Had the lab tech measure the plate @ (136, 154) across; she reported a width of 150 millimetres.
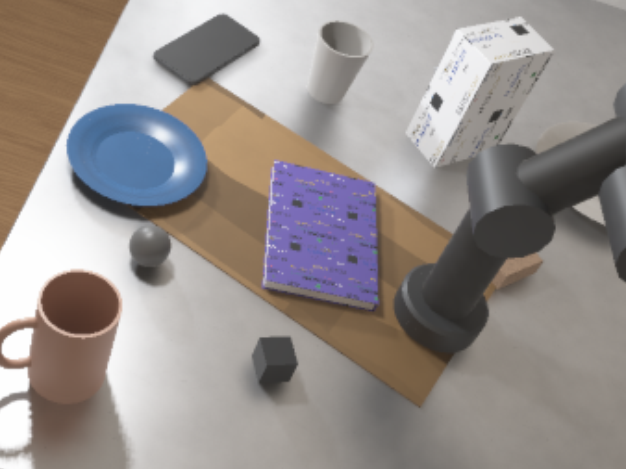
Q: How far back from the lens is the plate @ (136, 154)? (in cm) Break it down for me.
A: True size: about 15.0 cm, as given
Opposite edges: (67, 154), (204, 154)
Size in the image = 204 - 67 = 137 px
Focal length: about 990 px
Distance from the camera = focal length * true size / size in the image = 990 * 15.0 / 137 = 108.4 cm
